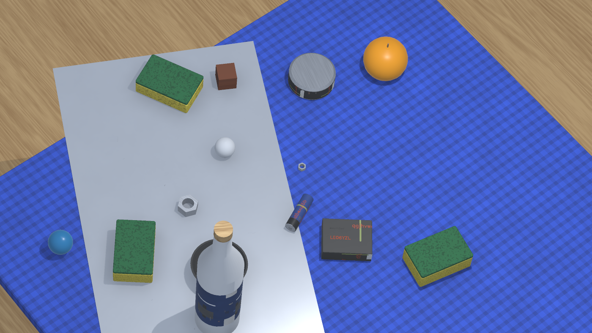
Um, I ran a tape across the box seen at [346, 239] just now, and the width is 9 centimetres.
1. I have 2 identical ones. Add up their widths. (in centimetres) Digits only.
18
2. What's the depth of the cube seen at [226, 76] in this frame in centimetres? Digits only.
383
